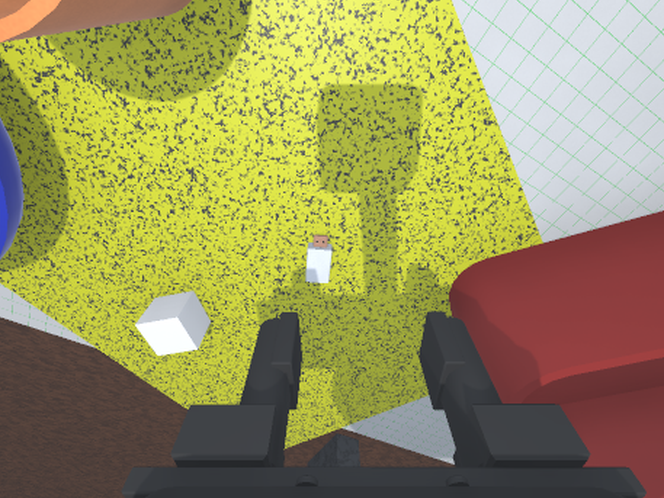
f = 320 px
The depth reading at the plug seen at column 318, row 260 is 186 mm.
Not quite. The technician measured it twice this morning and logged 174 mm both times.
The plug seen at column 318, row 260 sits 174 mm from the camera.
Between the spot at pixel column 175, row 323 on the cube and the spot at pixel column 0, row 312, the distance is 132 mm.
